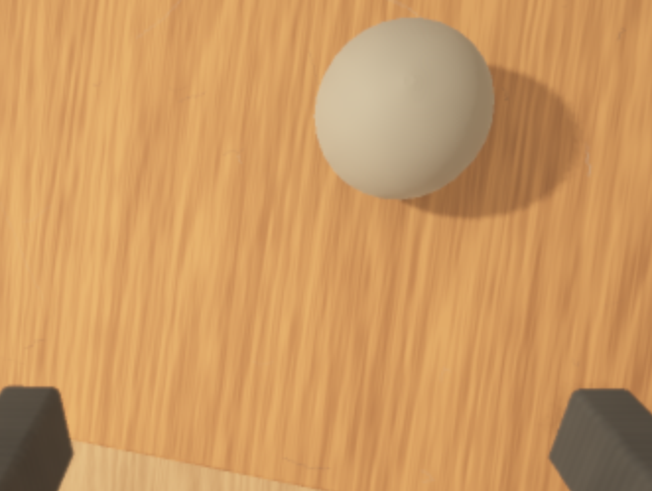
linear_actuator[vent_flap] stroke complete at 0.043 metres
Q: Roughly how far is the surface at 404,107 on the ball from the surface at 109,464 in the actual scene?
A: 1.031 metres
